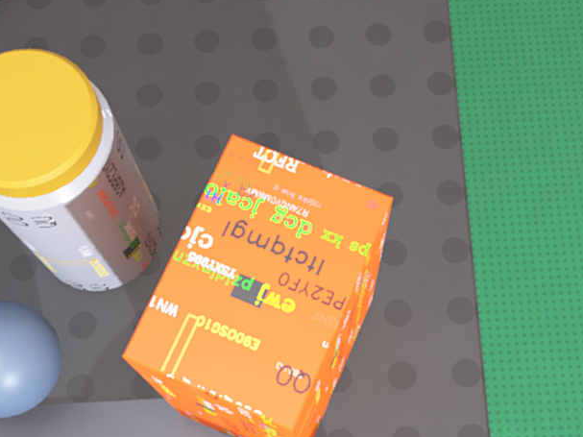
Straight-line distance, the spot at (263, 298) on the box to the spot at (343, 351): 10.1 cm.
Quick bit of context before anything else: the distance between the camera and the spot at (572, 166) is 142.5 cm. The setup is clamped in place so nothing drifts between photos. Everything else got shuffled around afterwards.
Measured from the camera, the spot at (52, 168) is 37.2 cm away.
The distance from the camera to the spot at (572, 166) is 142.5 cm.
